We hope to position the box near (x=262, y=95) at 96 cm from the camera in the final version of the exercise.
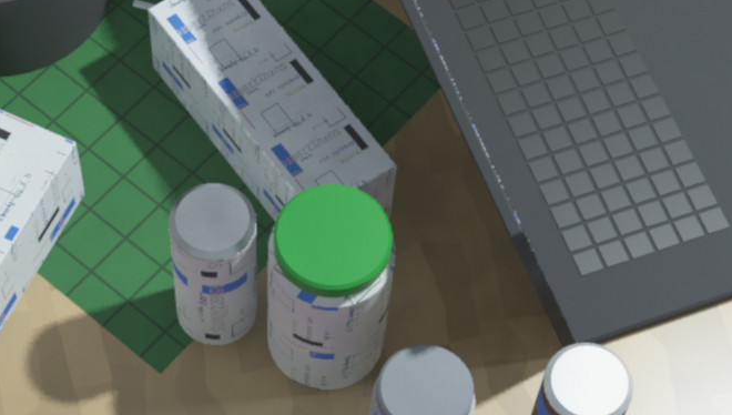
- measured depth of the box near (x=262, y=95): 127.1 cm
